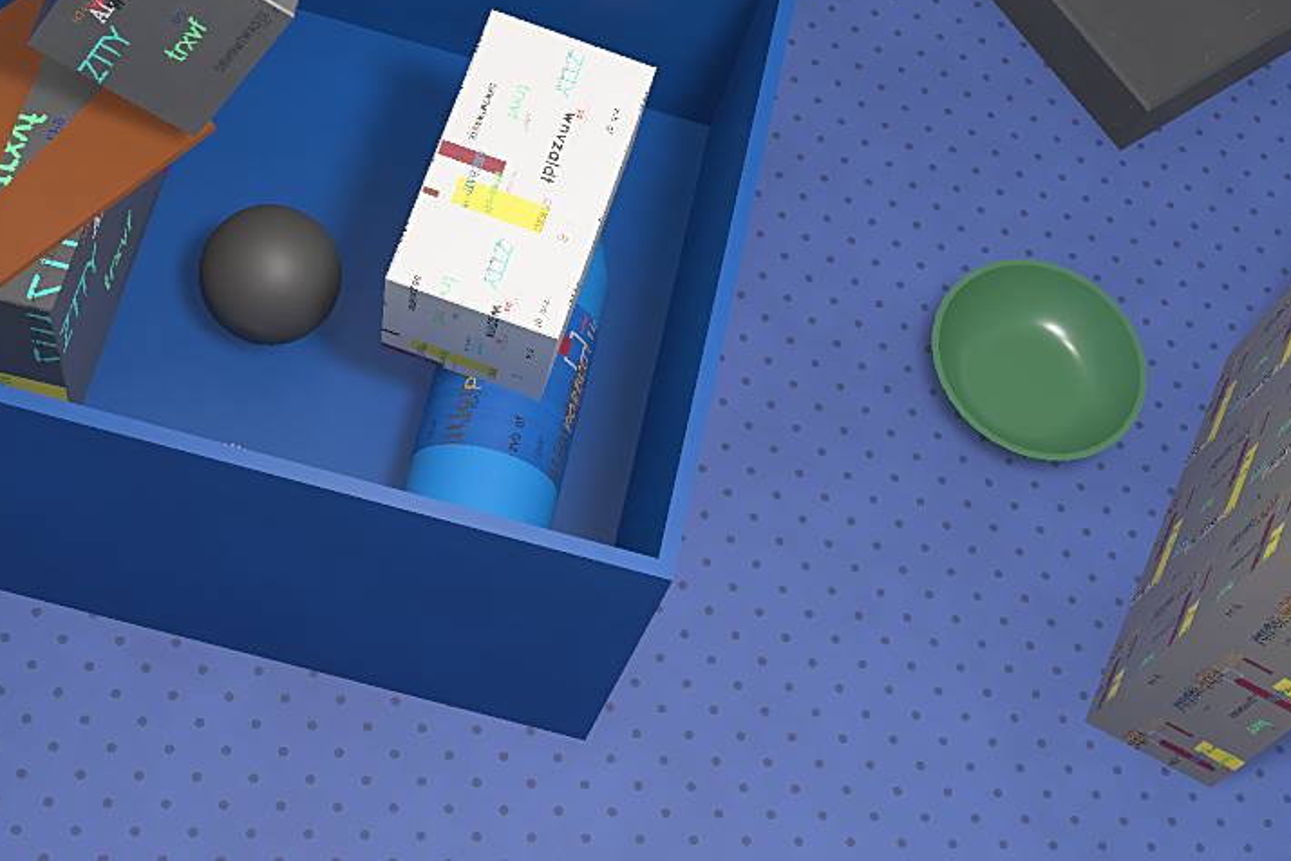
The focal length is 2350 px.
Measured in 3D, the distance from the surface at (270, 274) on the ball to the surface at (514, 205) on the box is 12.1 centimetres.
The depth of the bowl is 104.2 centimetres.
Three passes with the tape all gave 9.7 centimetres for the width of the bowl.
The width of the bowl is 9.7 centimetres.
